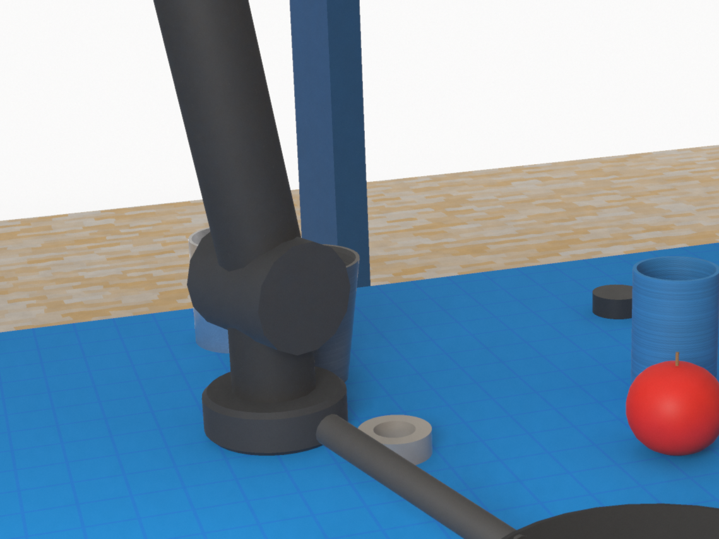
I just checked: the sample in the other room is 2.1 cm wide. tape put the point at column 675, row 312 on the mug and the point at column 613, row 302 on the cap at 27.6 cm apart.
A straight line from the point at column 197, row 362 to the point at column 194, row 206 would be 520.7 cm long.
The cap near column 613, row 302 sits 166.5 cm from the camera.
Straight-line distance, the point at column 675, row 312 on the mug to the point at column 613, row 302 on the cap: 27.6 cm.
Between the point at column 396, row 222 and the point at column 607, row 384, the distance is 488.5 cm.
